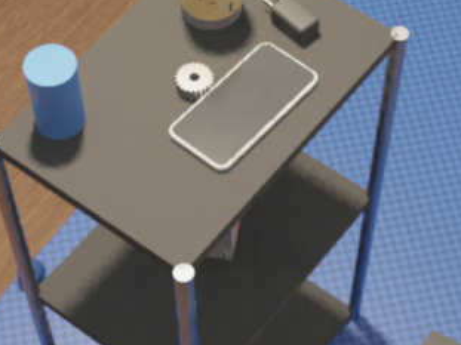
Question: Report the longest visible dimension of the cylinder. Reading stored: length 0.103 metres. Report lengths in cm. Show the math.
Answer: Physical size: about 10.3 cm, as given
There's nothing to calculate: the length is 10.3 cm.
